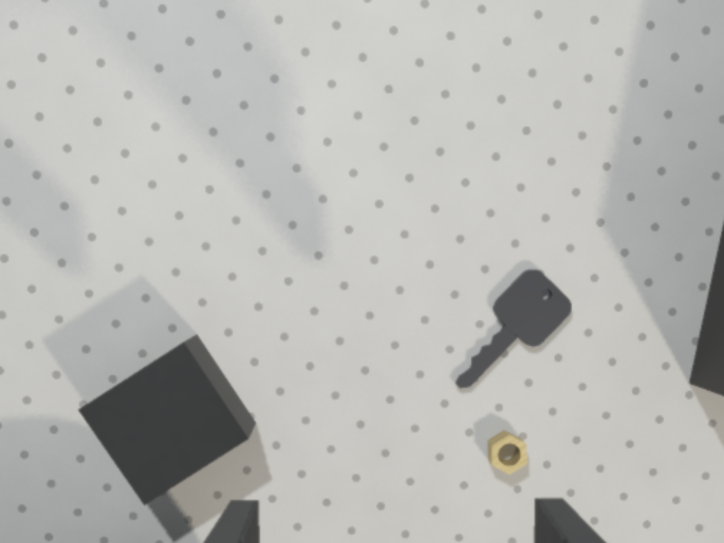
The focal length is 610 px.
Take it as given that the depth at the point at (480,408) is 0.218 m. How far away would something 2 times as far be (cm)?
43.6 cm.
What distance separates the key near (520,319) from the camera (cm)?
21.5 cm.
